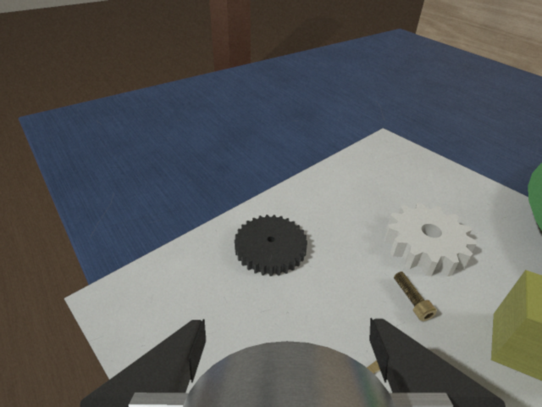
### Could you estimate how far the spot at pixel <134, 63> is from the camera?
2647 millimeters

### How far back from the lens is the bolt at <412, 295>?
241 millimeters

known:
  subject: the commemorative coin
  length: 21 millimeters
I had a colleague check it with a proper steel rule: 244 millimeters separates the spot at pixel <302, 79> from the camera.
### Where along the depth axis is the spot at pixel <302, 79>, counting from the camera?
244 millimeters

